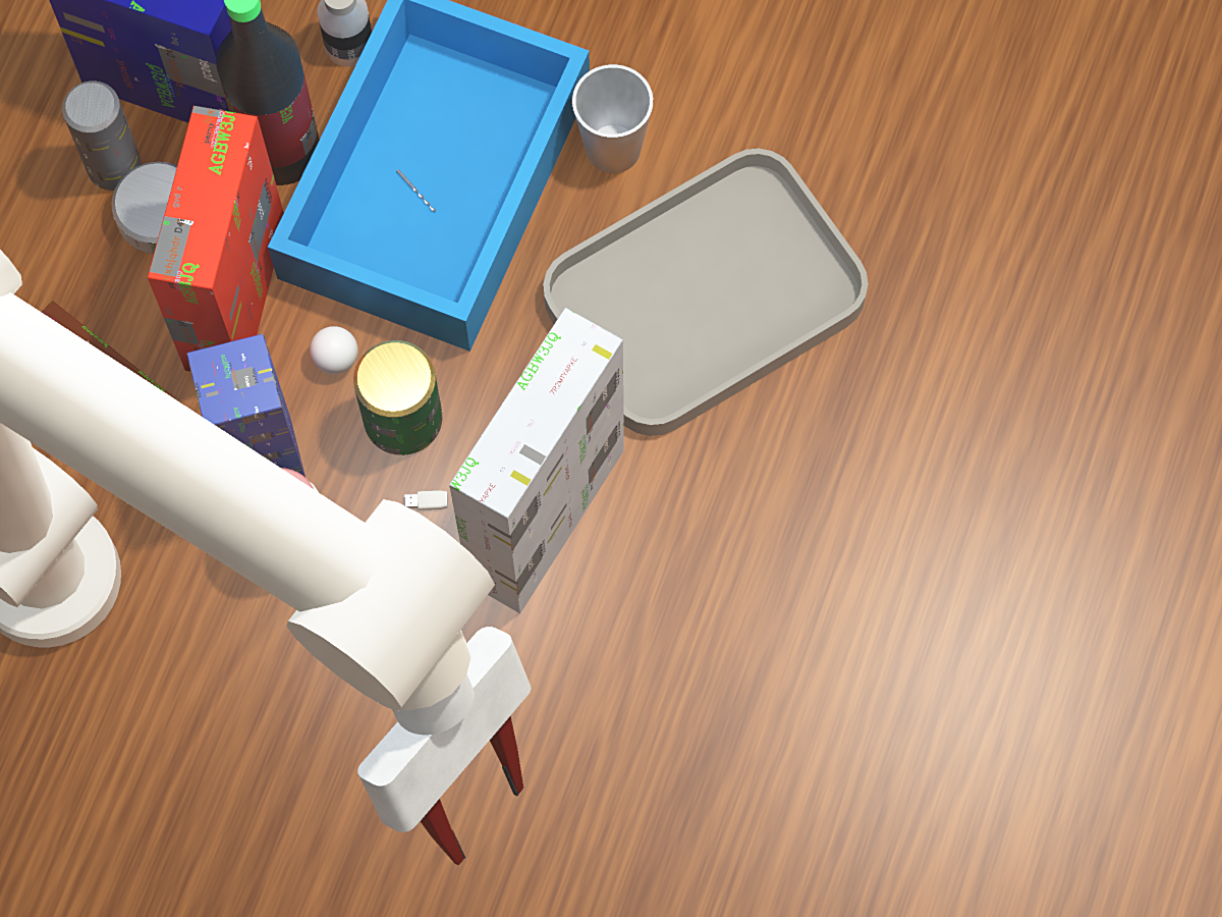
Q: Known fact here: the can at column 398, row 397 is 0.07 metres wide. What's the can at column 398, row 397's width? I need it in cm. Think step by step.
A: Real size ≈ 7.0 cm (given)
Answer: 7.0 cm
